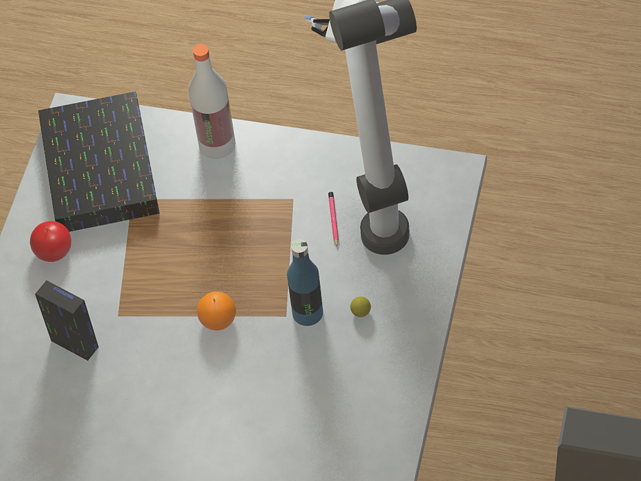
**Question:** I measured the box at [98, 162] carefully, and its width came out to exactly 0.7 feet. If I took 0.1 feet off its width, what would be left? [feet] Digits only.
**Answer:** 0.6

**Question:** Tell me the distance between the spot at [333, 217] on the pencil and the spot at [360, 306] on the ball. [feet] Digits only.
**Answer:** 0.8

